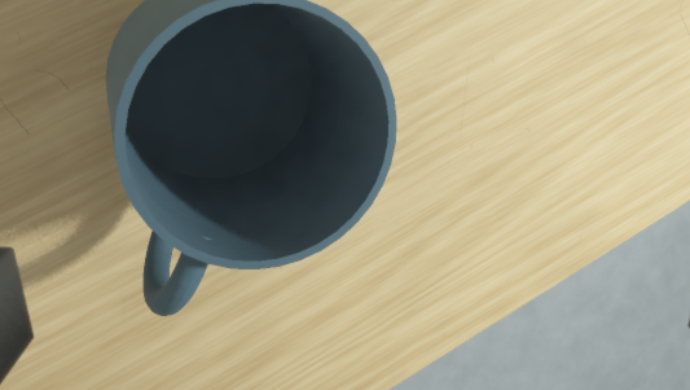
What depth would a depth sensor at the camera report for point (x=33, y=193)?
29.7 cm
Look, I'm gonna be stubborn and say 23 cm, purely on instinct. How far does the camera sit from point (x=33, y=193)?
29.7 cm
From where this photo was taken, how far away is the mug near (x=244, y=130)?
31.3 cm
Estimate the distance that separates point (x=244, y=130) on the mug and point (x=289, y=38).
4.5 cm
